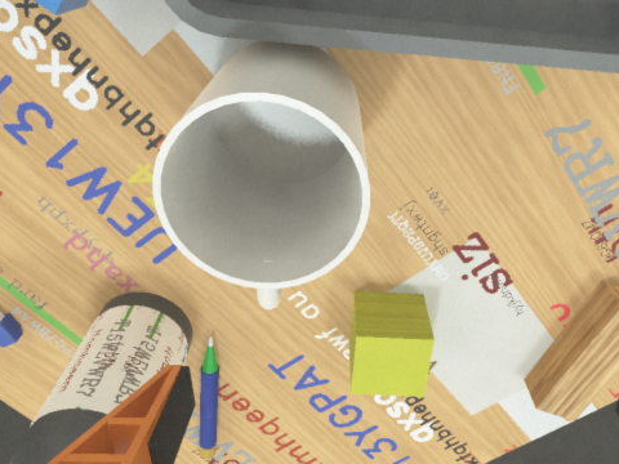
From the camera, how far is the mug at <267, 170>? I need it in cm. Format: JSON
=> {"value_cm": 32.7}
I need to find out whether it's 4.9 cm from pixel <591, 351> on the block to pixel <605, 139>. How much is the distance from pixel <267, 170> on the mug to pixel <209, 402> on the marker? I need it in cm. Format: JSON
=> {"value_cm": 18.7}
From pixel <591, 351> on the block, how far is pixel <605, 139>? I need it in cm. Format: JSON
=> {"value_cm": 13.8}
